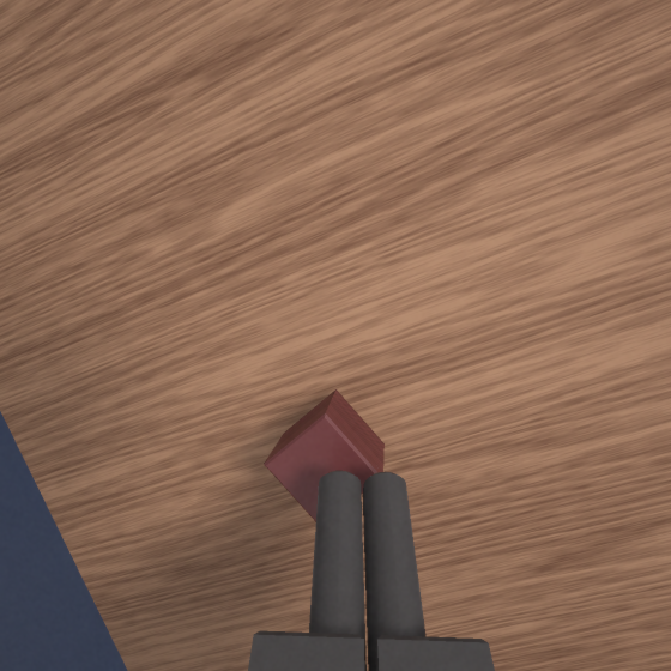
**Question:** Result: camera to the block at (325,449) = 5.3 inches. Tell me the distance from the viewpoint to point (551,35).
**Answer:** 5.2 inches

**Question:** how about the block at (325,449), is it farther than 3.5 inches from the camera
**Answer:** yes

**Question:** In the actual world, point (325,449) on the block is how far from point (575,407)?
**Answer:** 3.7 inches

